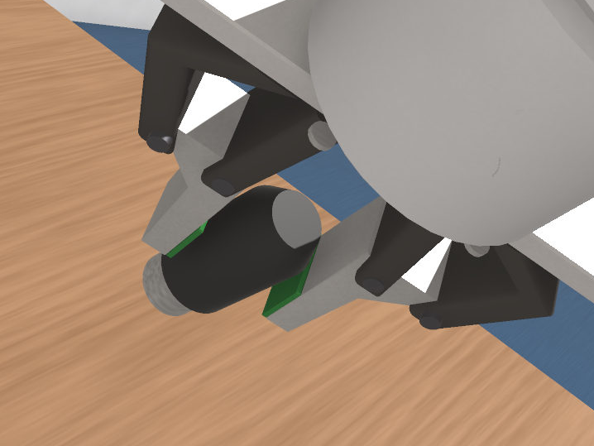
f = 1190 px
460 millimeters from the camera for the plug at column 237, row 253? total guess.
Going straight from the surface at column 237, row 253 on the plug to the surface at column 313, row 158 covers 2188 millimeters.
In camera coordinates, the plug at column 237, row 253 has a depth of 249 millimeters.
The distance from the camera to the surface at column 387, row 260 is 231 millimeters.
